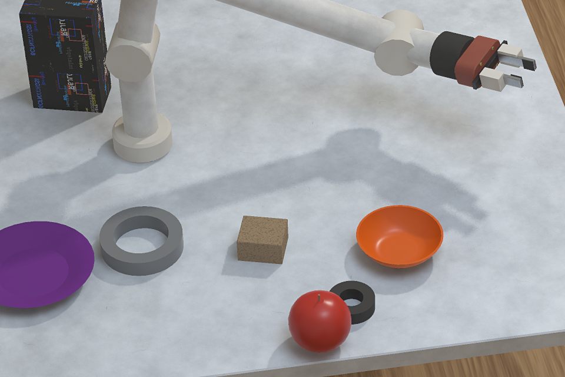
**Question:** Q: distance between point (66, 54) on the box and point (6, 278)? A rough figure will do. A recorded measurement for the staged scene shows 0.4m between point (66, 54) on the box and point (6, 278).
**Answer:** 0.4m.

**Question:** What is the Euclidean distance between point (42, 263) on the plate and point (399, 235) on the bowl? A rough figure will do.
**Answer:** Approx. 0.5m.

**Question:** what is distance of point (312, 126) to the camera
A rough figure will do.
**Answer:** Approx. 3m.

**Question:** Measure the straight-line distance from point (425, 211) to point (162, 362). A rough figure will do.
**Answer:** Approx. 0.5m.

